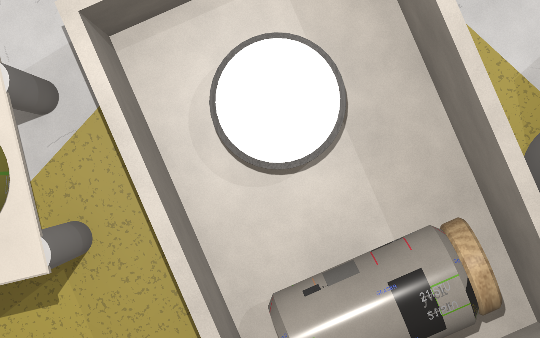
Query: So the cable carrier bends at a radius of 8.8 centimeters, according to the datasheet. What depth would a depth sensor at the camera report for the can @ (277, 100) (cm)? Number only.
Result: 68.5
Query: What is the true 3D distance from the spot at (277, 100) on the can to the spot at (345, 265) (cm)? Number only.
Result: 10.9
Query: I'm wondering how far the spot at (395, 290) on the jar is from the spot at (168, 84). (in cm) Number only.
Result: 19.9
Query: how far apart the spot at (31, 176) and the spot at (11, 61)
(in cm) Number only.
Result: 7.7
